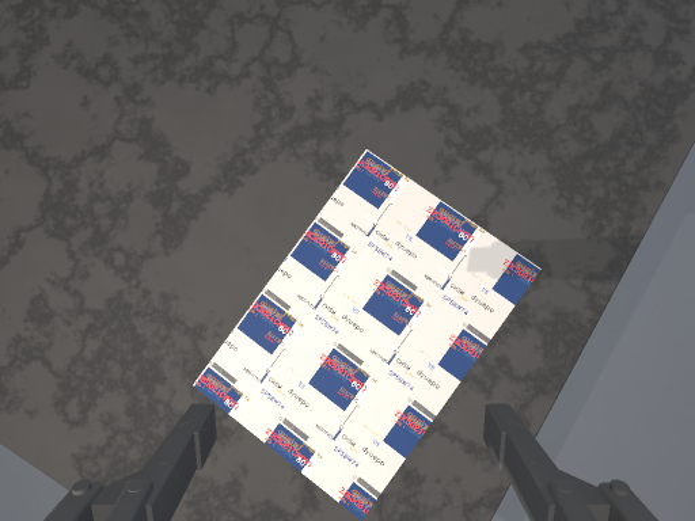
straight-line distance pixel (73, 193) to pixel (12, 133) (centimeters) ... 10.1
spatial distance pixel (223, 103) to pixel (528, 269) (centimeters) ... 35.7
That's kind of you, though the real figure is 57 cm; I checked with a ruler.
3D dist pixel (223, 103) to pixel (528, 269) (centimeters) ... 57
